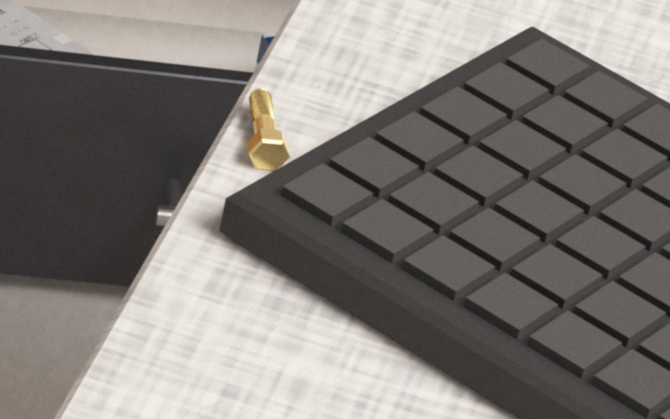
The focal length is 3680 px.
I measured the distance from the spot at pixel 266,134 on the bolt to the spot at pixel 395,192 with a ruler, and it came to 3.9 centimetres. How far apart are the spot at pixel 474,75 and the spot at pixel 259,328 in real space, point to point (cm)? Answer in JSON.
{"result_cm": 10.7}
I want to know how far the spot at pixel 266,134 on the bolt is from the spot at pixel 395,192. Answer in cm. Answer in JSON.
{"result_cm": 3.9}
